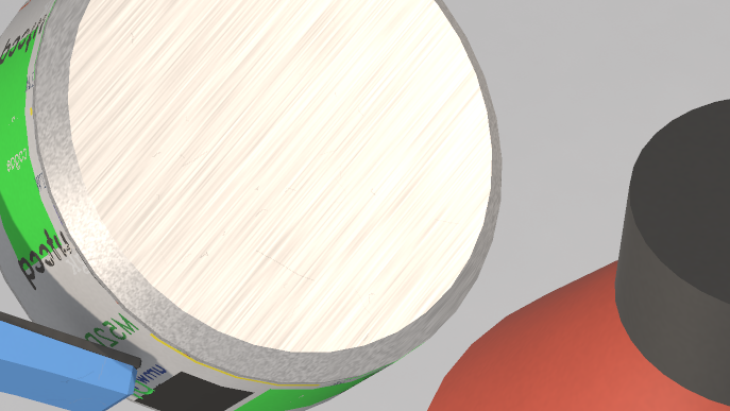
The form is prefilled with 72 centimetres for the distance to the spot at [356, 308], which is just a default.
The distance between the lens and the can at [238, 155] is 88.3 centimetres.
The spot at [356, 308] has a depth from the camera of 88.5 centimetres.
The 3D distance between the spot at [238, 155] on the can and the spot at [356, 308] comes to 3.1 centimetres.
